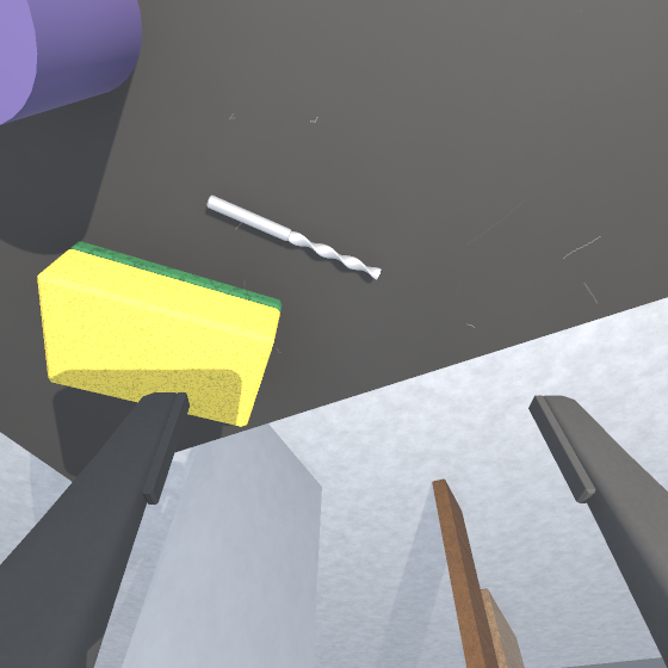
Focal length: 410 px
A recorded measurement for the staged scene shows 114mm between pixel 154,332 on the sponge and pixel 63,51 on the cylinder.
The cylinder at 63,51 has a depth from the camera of 116mm.
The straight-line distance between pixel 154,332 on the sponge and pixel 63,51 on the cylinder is 114mm.
